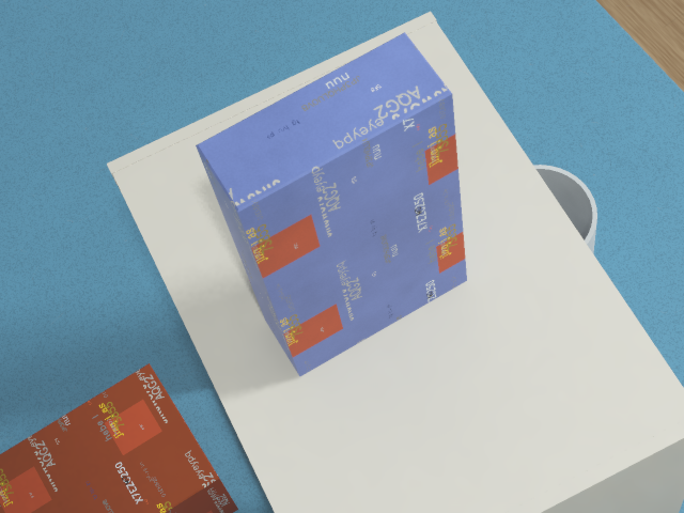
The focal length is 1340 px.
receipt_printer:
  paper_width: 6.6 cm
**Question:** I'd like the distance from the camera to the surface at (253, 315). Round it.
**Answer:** 65 cm.

